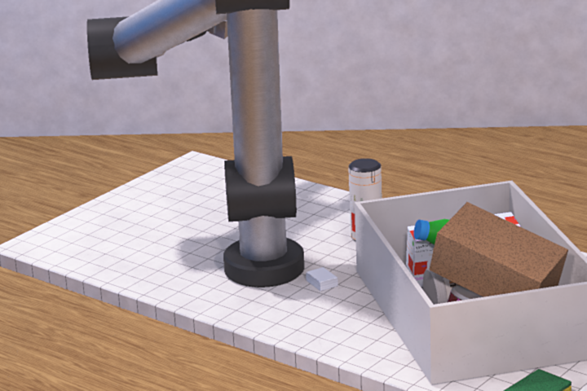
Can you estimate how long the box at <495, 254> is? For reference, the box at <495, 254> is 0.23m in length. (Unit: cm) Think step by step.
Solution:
Actual size = 23.0 cm, as given
No estimate is needed, so the answer is 23.0 cm.
